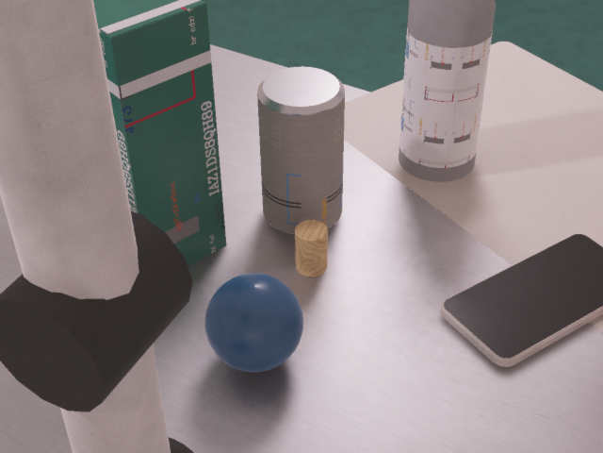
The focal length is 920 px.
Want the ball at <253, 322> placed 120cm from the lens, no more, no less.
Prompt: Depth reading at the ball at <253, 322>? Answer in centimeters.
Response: 58.7 cm.

